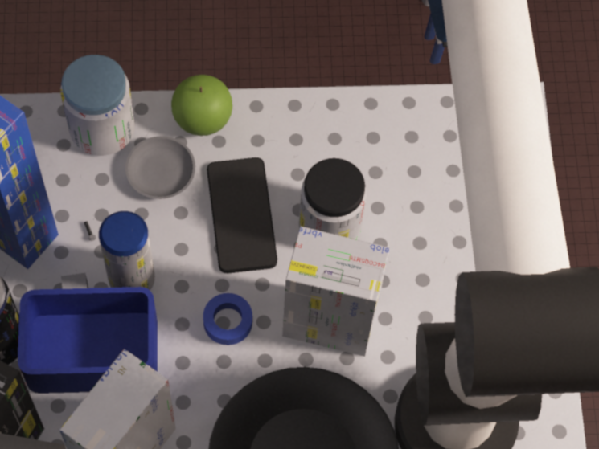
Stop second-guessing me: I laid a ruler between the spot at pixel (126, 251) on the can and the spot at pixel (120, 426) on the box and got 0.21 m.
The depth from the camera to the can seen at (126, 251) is 1.66 m.
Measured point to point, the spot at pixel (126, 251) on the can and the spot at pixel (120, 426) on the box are 0.21 m apart.
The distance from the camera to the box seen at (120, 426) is 1.54 m.
